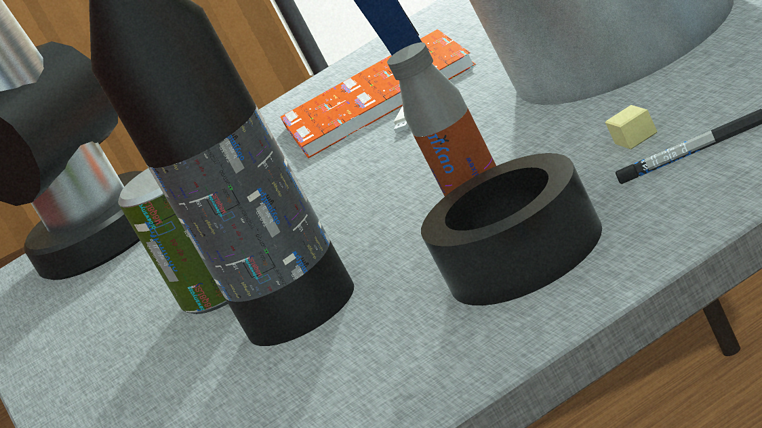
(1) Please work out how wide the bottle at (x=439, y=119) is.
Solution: 43 mm.
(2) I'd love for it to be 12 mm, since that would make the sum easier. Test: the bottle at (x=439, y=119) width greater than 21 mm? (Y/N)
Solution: Y.
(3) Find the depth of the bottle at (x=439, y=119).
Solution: 1187 mm.
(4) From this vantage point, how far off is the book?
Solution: 1574 mm.
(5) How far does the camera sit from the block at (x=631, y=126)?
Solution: 1214 mm.
